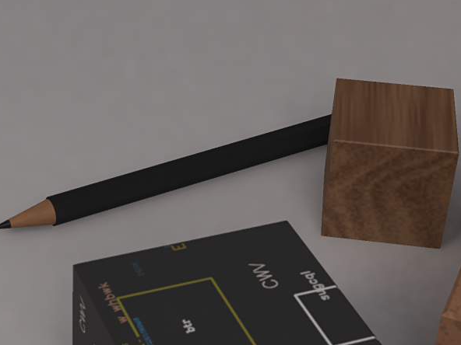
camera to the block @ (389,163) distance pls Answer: 32.6 cm
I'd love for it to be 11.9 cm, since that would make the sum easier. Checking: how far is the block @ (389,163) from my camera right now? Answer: 32.6 cm
